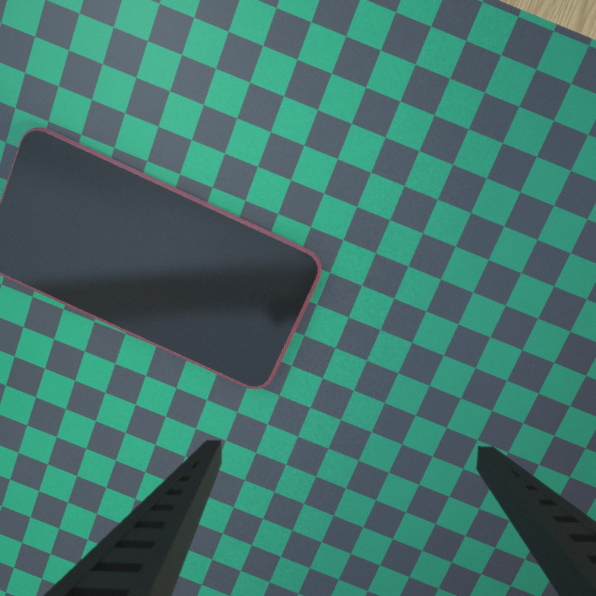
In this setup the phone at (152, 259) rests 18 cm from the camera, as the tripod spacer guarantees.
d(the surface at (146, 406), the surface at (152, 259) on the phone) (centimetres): 7
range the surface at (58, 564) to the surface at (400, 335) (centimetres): 21
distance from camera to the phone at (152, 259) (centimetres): 18
